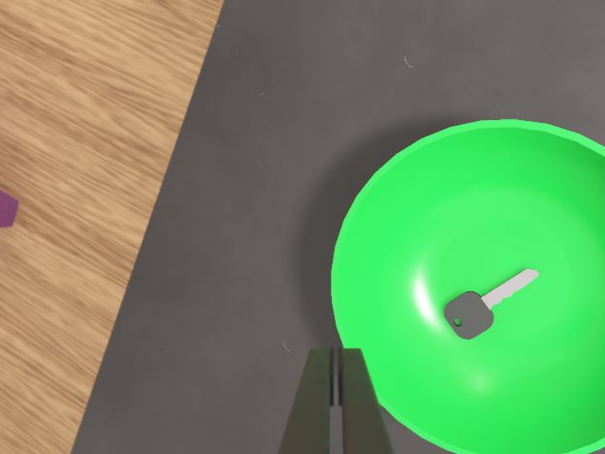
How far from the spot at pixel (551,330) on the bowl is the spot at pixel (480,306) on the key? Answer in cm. About 3.4cm, straight-line.
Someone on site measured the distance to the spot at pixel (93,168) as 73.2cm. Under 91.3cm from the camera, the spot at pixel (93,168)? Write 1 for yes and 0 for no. 1
